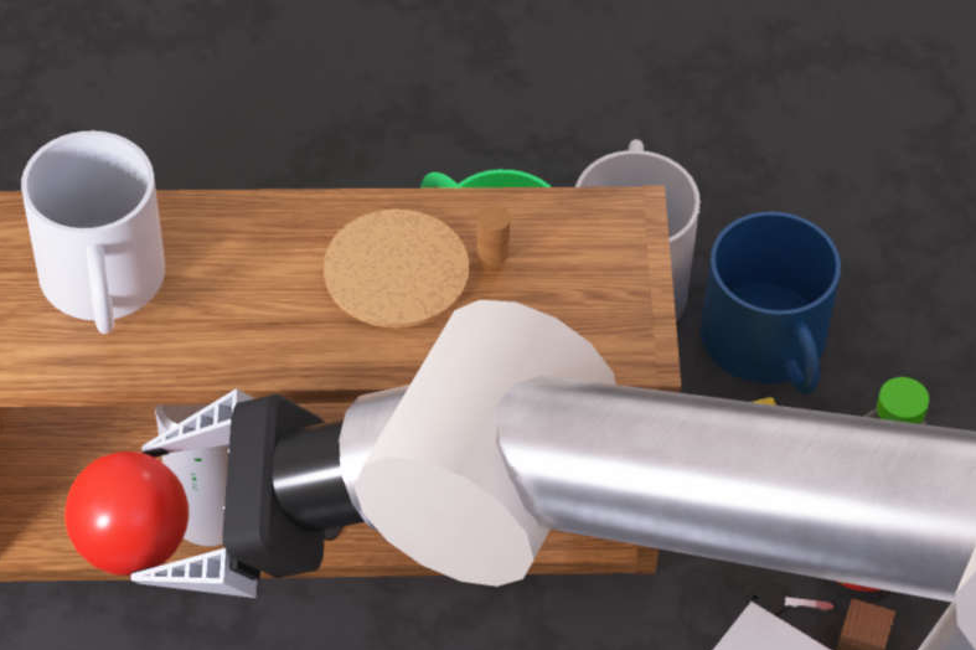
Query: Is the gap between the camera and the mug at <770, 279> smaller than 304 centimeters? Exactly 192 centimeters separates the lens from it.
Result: Yes.
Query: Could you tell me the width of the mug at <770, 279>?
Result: Around 9 centimeters.
